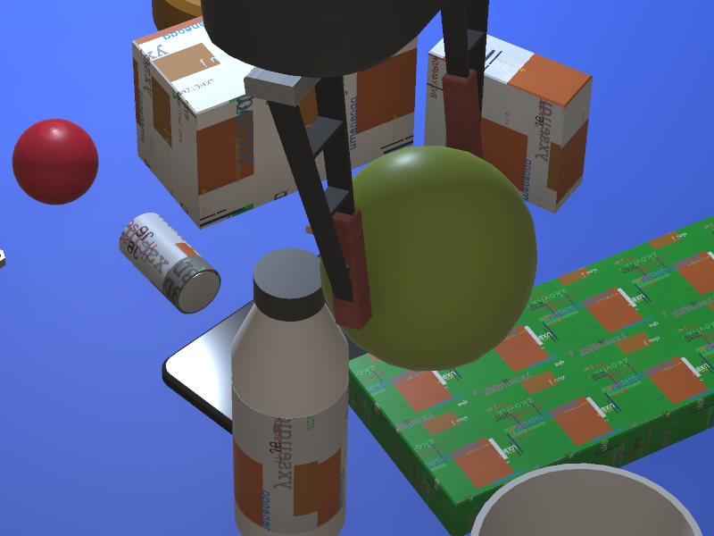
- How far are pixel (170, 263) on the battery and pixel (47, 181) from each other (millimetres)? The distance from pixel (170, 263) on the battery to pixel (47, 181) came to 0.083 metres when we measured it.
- 83 millimeters
